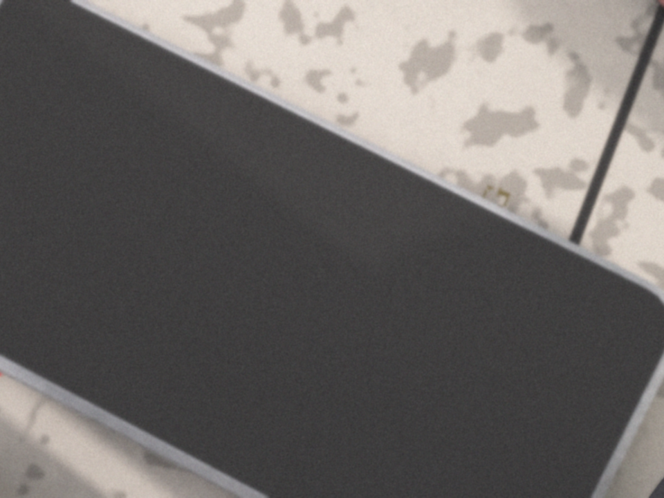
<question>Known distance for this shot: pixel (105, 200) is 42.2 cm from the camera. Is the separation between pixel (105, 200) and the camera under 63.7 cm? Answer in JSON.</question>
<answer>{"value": true}</answer>
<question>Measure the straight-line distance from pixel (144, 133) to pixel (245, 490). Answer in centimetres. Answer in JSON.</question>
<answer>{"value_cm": 7.3}</answer>
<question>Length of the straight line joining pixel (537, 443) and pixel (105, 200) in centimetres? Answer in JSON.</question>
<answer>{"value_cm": 9.5}</answer>
